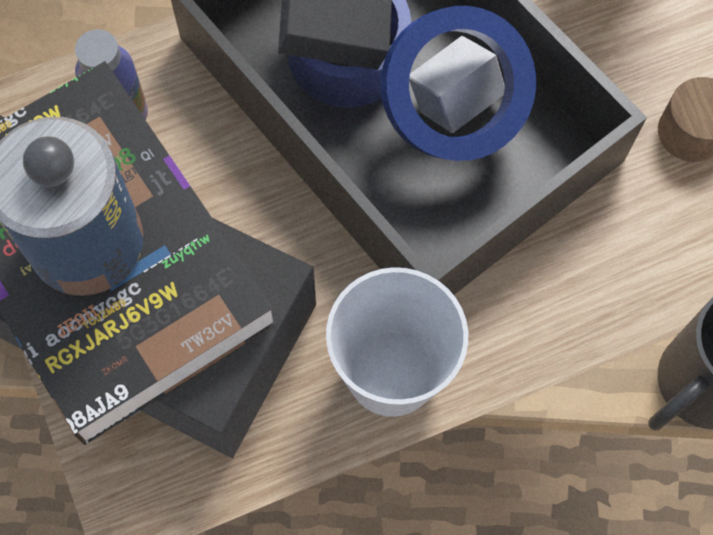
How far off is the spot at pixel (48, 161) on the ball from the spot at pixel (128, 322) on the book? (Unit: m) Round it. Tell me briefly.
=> About 0.15 meters, straight-line.
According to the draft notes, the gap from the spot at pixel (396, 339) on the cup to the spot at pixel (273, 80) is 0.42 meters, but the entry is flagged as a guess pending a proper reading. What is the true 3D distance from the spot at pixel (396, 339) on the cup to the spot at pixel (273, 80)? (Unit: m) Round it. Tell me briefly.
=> Roughly 0.23 meters in a straight line.
